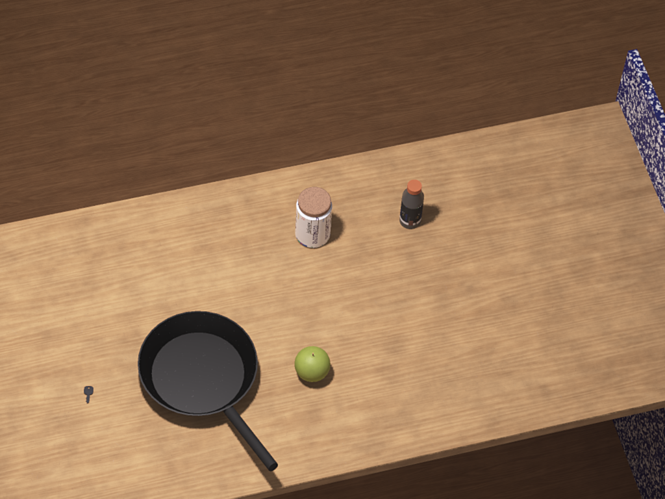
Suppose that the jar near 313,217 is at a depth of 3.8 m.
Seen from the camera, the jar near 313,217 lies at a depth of 3.8 m.
